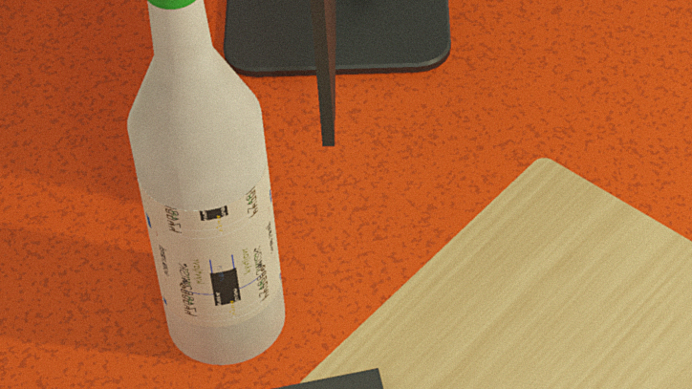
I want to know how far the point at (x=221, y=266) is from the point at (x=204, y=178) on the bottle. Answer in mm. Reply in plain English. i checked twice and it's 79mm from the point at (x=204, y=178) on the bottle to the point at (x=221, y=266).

It comes to 79mm.

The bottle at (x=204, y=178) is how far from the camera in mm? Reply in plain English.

955mm.

